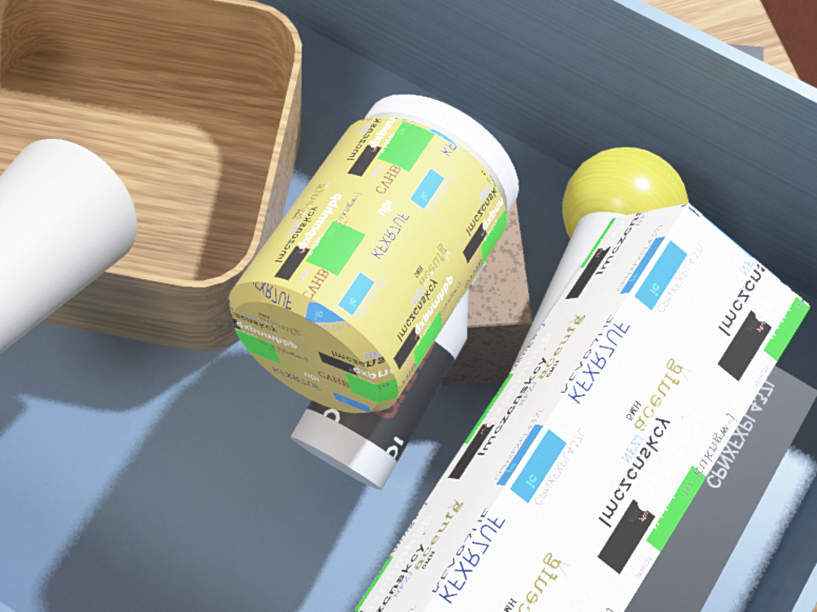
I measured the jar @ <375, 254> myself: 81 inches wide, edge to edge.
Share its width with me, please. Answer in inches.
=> It looks closer to 3.3 inches, so I'd double-check that 81 inches.
